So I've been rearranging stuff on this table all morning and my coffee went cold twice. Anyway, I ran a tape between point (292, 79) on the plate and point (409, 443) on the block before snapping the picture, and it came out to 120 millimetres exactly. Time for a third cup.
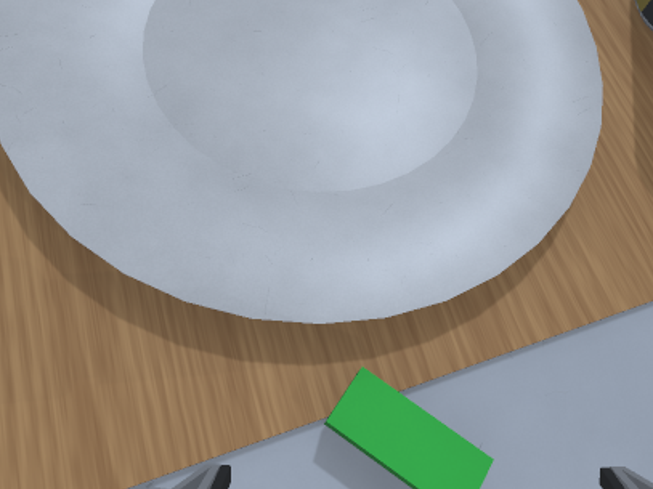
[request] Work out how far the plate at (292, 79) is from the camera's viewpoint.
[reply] That's 186 millimetres.
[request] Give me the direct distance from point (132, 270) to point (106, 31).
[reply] 86 millimetres
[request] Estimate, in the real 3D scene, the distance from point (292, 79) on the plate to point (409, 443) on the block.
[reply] It comes to 120 millimetres.
